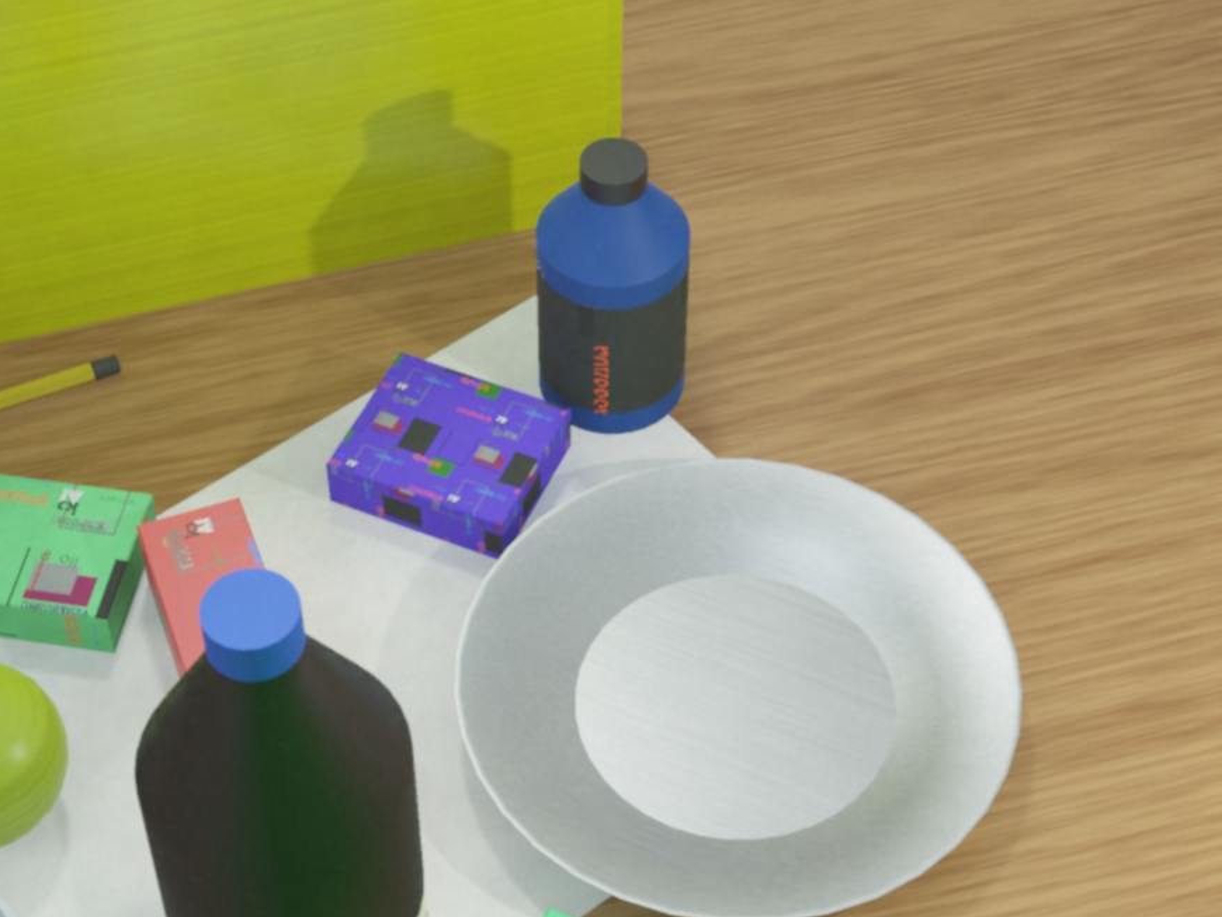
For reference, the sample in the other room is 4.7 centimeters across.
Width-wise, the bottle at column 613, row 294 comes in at 7 centimeters.
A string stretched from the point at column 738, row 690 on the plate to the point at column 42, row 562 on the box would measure 31 centimeters.
